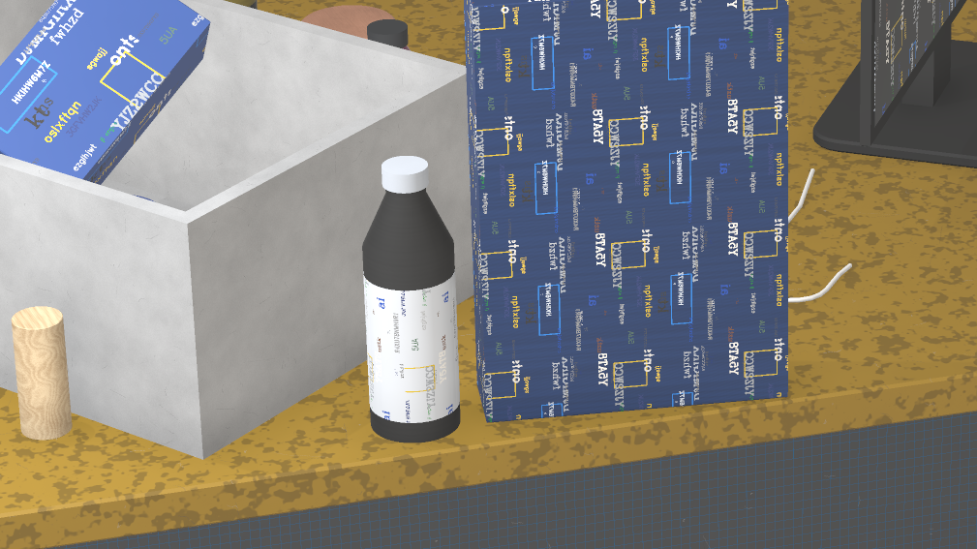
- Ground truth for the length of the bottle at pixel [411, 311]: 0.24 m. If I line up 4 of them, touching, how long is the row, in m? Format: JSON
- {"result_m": 0.96}
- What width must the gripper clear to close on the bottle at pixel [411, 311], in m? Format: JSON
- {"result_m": 0.07}
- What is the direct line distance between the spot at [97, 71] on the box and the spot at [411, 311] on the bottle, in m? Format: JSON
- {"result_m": 0.41}
